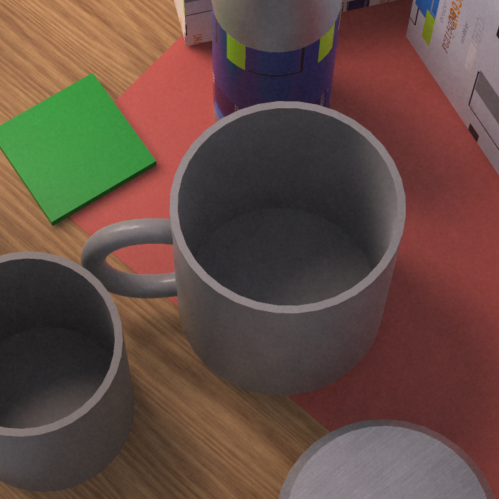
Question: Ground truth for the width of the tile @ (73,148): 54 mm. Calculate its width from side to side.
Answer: 54 mm

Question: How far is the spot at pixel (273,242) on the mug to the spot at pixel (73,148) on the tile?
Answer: roughly 99 mm

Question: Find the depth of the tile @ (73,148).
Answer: roughly 679 mm

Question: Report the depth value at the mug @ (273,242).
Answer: roughly 657 mm

